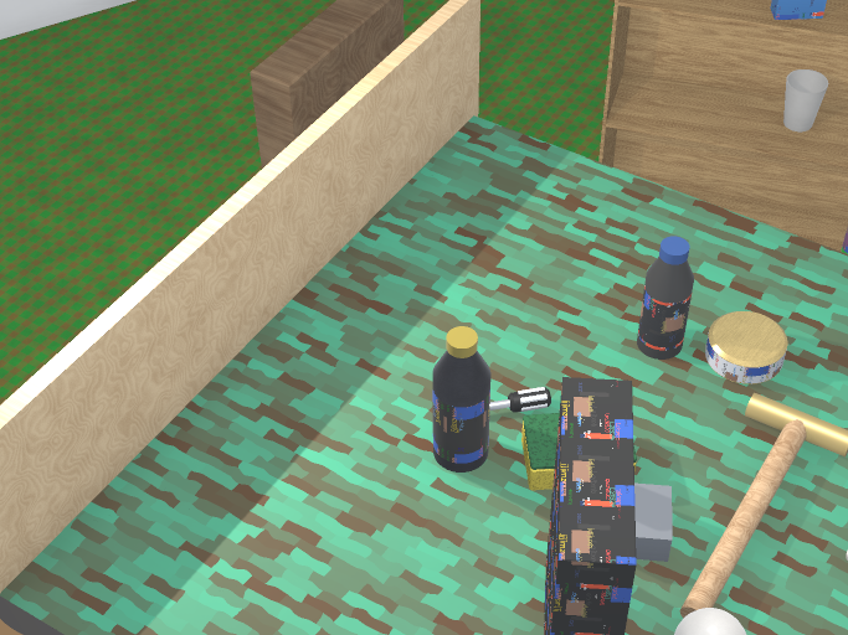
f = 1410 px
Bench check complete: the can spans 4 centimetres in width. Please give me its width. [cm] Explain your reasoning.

True size = 4.0 cm (from the question)
So the width is 4.0 cm.
